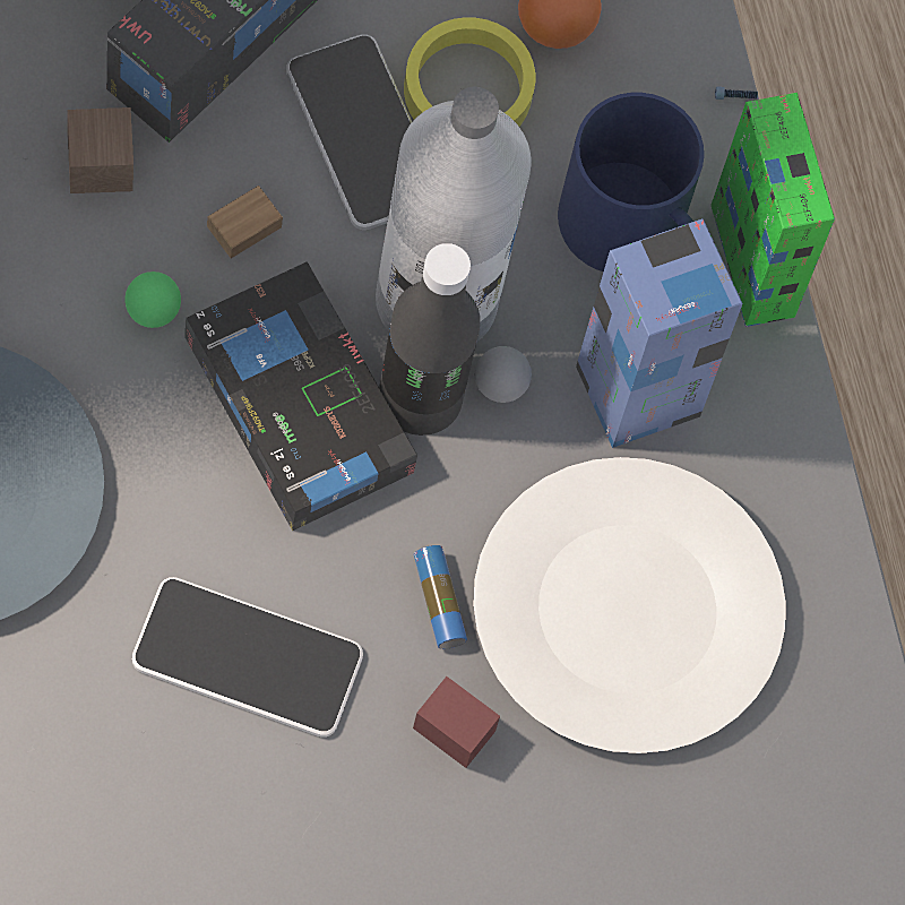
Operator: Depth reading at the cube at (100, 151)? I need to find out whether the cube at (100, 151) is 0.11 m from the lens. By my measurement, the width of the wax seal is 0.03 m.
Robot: I'd estimate 3 m.
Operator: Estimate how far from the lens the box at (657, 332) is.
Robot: Somewhere near 2.79 m.
